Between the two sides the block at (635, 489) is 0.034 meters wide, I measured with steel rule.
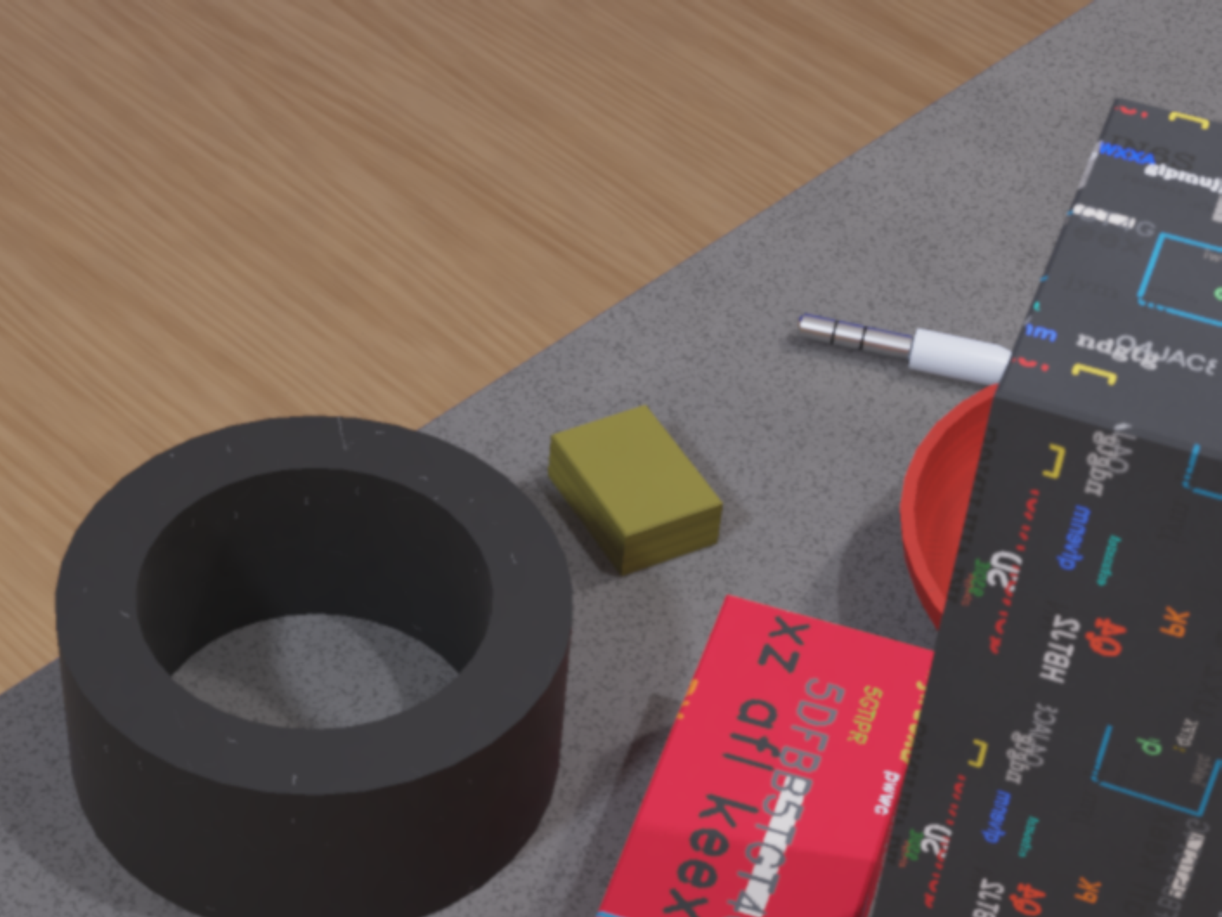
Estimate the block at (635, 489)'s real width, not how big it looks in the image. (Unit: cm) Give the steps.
Physical size = 3.4 cm (given)
No estimate is needed, so the answer is 3.4 cm.
